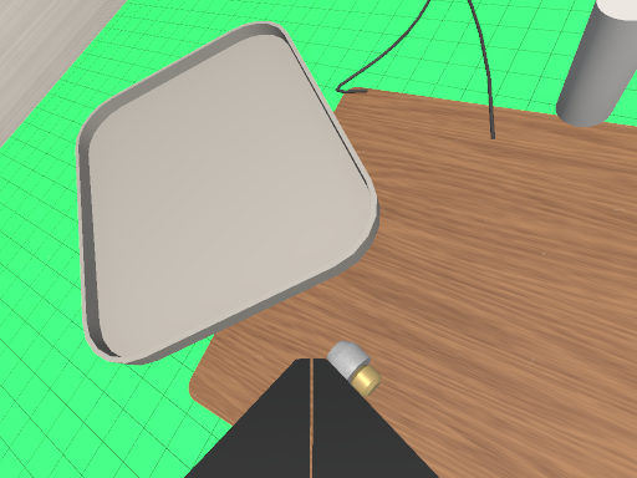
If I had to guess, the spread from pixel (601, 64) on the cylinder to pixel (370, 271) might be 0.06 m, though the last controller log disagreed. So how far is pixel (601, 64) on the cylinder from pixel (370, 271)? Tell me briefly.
Close to 0.193 m.

